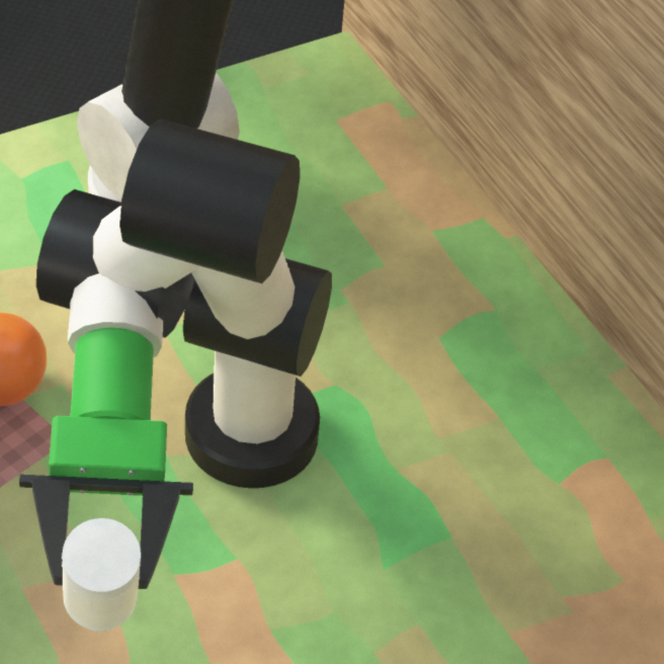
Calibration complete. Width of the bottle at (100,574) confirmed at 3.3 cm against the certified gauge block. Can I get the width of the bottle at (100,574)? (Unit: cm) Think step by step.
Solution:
Physical span = 3.3 cm (your figure)
No estimate is needed, so the answer is 3.3 cm.
